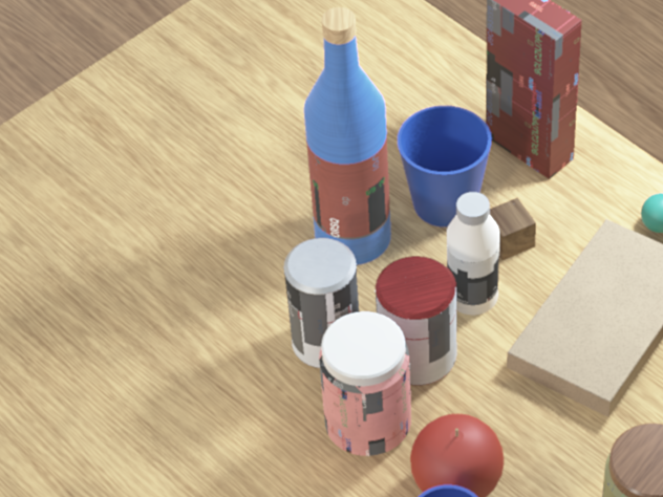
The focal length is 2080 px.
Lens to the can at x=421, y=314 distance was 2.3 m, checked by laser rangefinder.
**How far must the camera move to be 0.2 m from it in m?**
2.1 m

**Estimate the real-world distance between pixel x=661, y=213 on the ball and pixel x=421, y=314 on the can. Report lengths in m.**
about 0.37 m

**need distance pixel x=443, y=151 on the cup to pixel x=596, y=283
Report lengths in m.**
about 0.27 m

